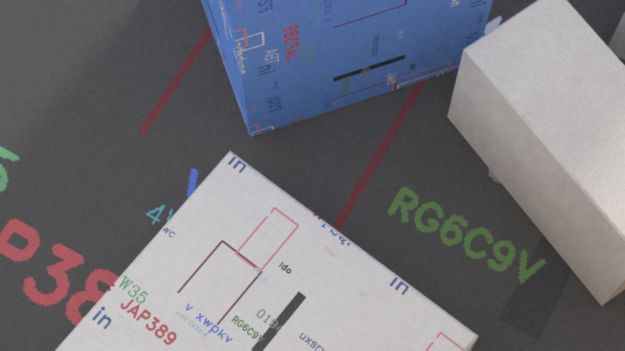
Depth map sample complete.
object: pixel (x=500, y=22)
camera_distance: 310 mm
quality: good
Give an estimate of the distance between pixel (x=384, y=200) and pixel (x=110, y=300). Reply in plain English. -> It comes to 72 mm.
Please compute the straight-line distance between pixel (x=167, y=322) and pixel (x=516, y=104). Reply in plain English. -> I get 89 mm.
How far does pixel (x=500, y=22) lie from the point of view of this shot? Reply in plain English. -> It's 310 mm, as stated.
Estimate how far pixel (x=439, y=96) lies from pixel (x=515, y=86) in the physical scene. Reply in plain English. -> Straight line: 43 mm.
